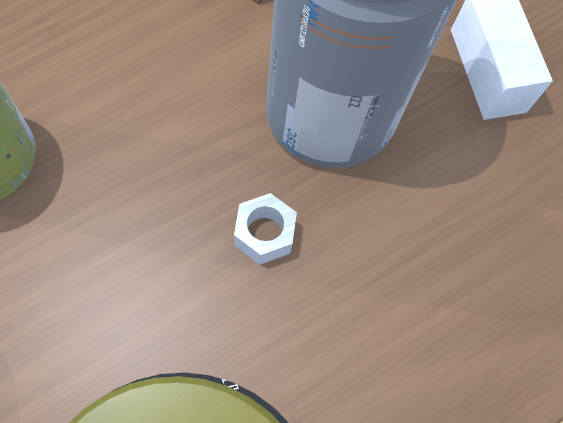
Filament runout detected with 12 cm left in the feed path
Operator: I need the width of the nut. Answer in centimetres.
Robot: The nut: about 3 cm.
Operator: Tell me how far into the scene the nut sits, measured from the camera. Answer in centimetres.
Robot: The depth is 34 cm.
